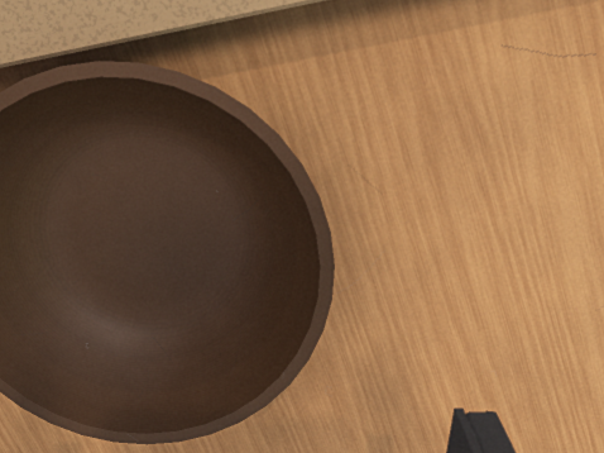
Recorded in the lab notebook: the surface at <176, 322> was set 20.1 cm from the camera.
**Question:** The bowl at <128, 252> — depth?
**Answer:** 19.5 cm

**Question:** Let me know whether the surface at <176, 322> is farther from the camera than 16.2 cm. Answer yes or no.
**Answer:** yes

